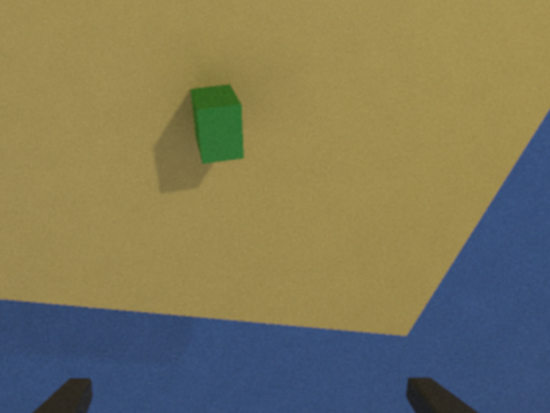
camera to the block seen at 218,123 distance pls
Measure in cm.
36.1 cm.
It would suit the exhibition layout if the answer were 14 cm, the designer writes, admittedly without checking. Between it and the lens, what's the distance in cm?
36.1 cm.
